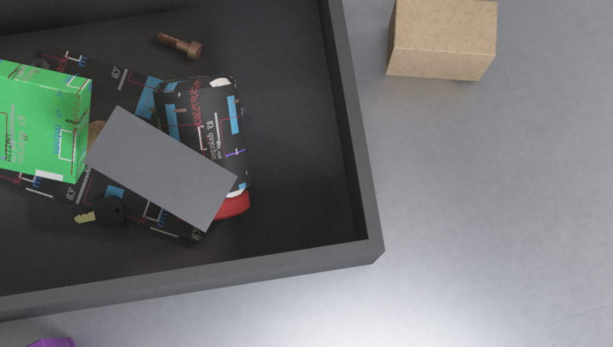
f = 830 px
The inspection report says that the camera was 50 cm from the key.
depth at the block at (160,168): 41 cm
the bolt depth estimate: 52 cm
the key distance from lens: 50 cm
